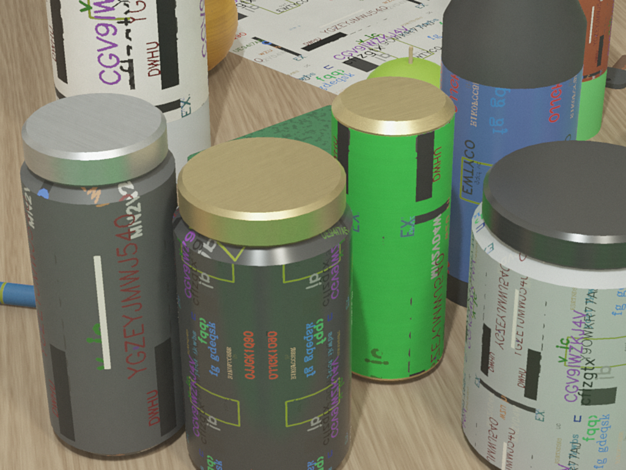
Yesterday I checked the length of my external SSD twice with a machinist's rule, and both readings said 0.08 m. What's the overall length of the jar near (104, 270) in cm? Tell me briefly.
The longest visible dimension of the jar near (104, 270) is 15.4 cm.

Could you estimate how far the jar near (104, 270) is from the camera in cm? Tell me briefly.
In camera coordinates, the jar near (104, 270) has a depth of 57.9 cm.

